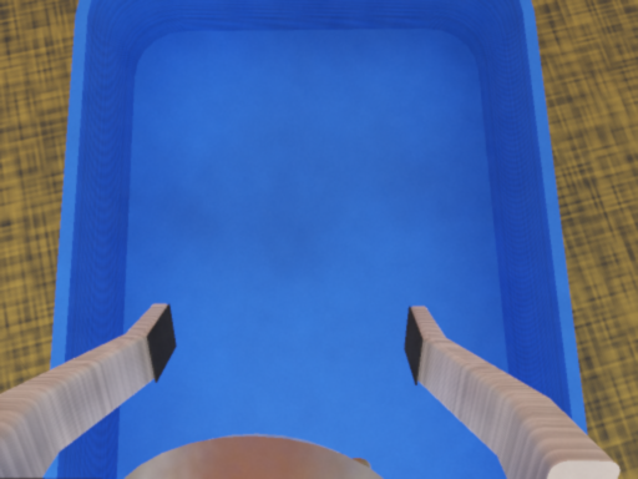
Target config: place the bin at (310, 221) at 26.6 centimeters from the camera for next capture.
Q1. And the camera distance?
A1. 20.8 centimeters.

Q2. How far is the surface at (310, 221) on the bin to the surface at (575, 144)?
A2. 15.6 centimeters.

